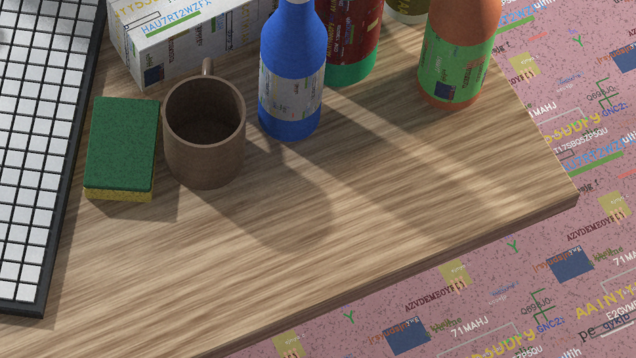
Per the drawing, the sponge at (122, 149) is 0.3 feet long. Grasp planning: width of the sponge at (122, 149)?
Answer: 0.2 feet wide.
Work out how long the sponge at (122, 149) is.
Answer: No need to estimate: it's 0.3 feet.
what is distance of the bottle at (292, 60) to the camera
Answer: It's 4.6 feet away.
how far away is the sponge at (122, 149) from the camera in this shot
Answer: That's 4.9 feet.
